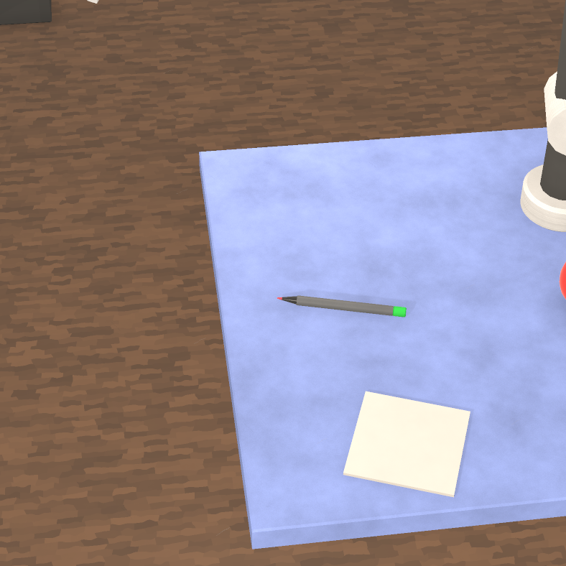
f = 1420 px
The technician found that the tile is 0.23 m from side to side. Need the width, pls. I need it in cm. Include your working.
Actual size ~ 23.0 cm, as given
So the width is 23.0 cm.
